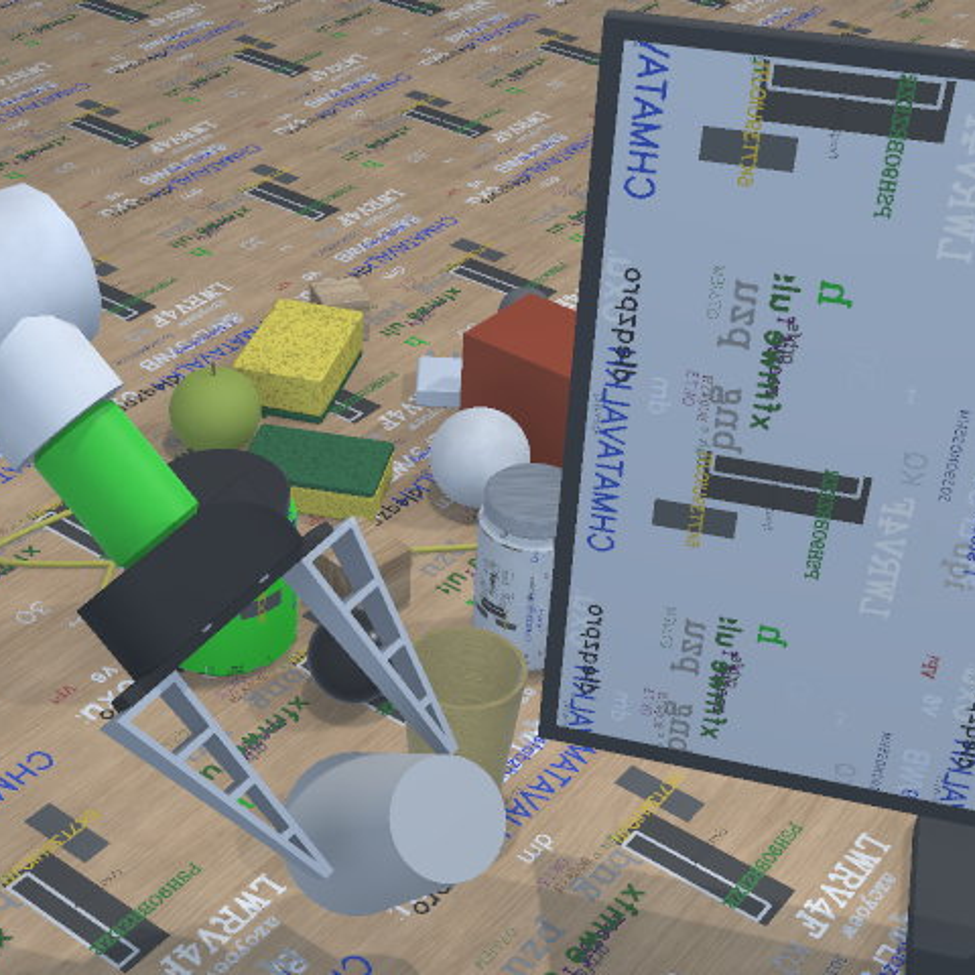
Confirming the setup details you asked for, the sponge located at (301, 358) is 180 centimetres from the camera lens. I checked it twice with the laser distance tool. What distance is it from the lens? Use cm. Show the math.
Depth: about 180.0 cm (as stated)
So the depth is 180.0 cm.
